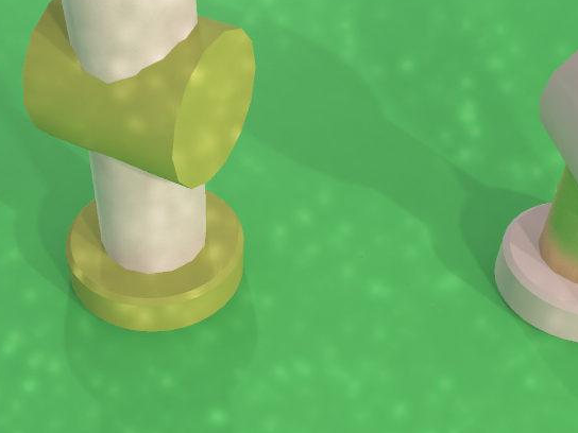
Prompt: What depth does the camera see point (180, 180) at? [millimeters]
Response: 533 millimetres.

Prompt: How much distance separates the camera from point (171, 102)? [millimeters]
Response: 502 millimetres.

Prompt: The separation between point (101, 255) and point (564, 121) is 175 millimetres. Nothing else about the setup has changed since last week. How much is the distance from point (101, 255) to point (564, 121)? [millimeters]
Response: 175 millimetres.

